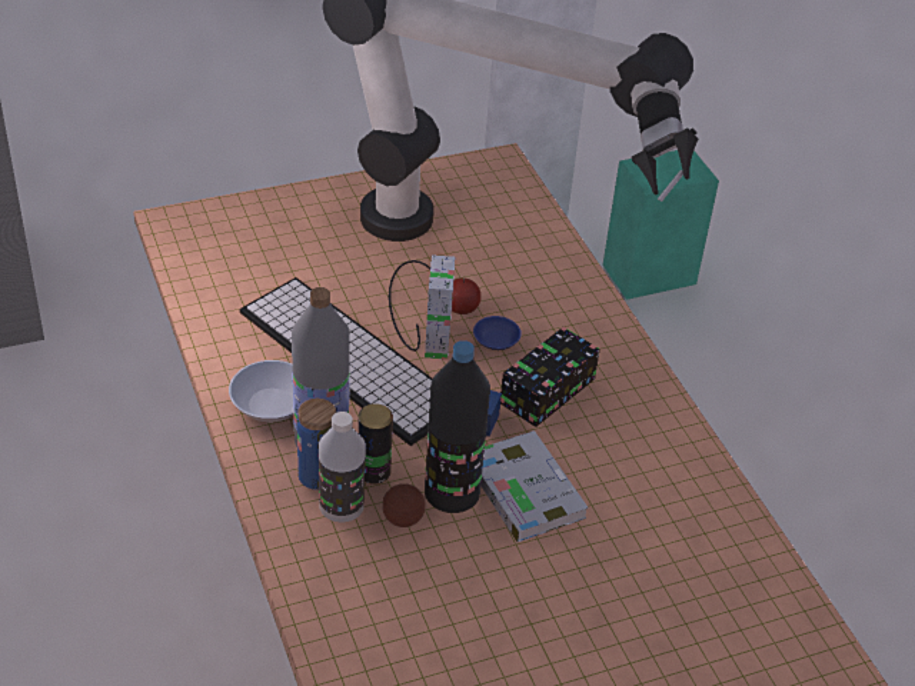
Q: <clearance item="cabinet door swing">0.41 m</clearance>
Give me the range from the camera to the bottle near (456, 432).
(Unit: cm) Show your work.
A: Actual size ≈ 8.2 cm
Edges: (429, 424), (485, 428)
Size in pixels = √((485 - 429)² + (428 - 424)²) = 56 px
Focal length ≈ 1470 px
Depth = focal length · actual size / size in pixels = 1470 · 8.2 / 56 = 215.2 cm
